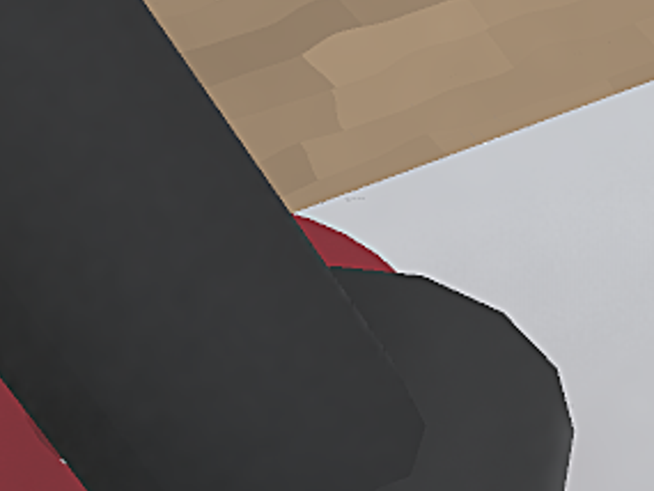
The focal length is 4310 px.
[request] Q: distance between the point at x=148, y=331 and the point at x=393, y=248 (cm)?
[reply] 39.3 cm
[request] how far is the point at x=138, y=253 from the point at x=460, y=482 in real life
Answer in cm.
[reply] 7.7 cm
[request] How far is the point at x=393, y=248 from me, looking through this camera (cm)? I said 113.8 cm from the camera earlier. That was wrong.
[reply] 103.9 cm
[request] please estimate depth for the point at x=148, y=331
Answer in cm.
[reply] 64.9 cm
